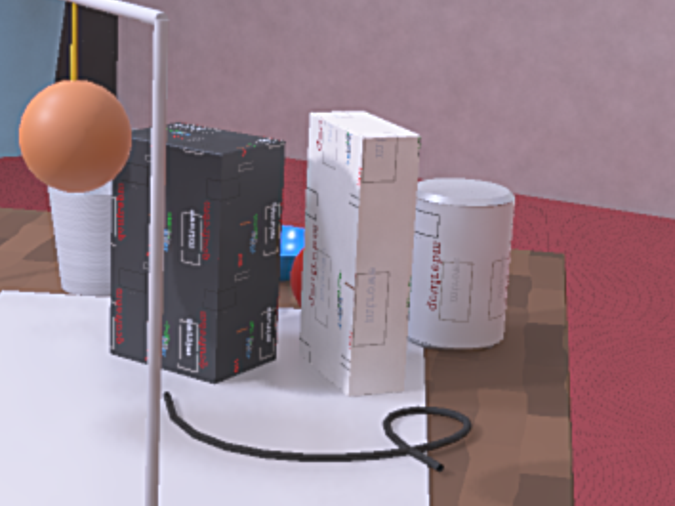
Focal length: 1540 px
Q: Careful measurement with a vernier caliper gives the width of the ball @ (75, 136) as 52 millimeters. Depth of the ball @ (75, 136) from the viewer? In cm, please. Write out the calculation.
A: Physical size = 5.2 cm (from the question)
Opposite edges: (20, 136), (130, 136)
Apparent size = 130 − 20 = 110 px
Distance from the camera = focal length × physical size ÷ apparent size = 1540 × 5.2 ÷ 110 = 72.8 cm
